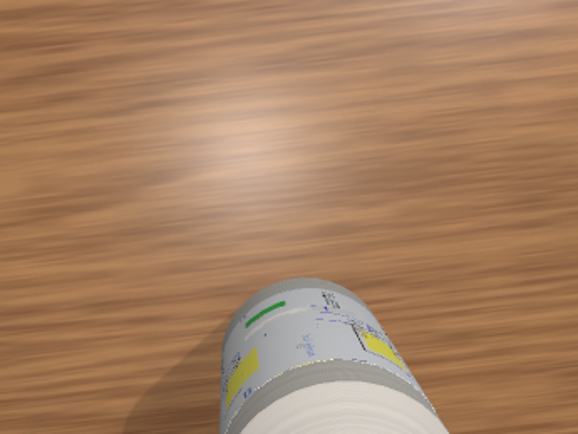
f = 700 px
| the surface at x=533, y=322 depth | 287 mm. |
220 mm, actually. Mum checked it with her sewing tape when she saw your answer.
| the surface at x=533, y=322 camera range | 220 mm. |
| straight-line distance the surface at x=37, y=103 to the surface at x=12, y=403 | 92 mm. |
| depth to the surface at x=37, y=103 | 195 mm. |
